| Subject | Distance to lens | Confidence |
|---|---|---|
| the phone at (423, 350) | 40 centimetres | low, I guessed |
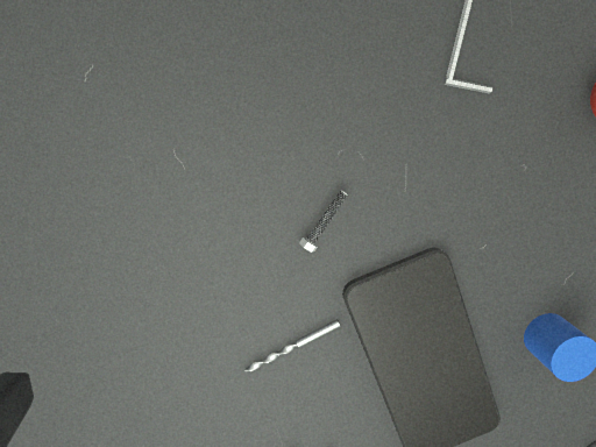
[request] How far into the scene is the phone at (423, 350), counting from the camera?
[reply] 32.1 centimetres.
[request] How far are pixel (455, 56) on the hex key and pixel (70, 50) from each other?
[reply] 20.5 centimetres.
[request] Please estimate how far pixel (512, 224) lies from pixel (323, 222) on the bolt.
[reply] 12.1 centimetres.
